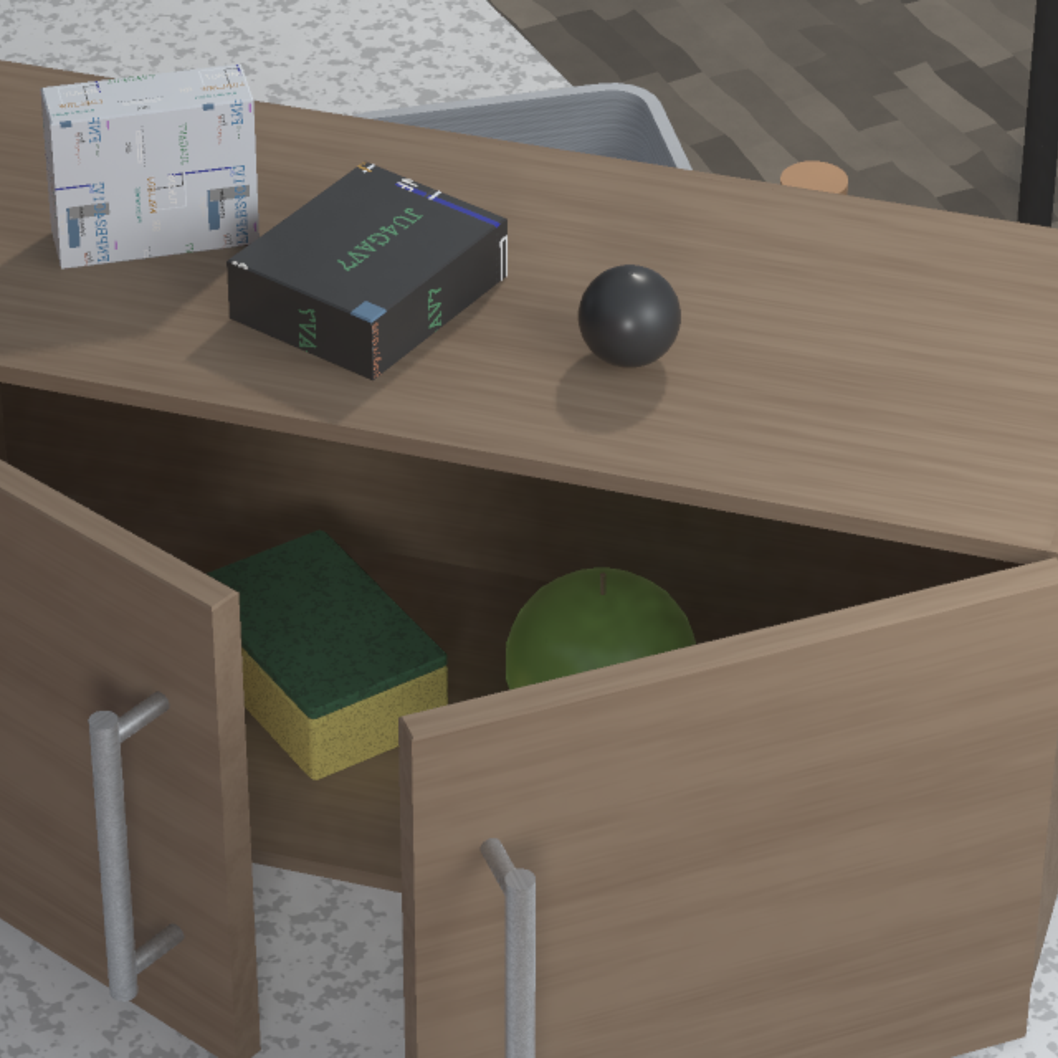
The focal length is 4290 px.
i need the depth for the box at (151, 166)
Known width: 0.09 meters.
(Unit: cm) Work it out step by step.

True size ≈ 9.0 cm (your figure)
Endpoints: (48, 178), (255, 153)
Size in pixels = √((255 − 48)² + (178 − 153)²) = 209 px
Depth = focal length × true size / size in pixels = 4290 × 9.0 / 209 = 184.7 cm
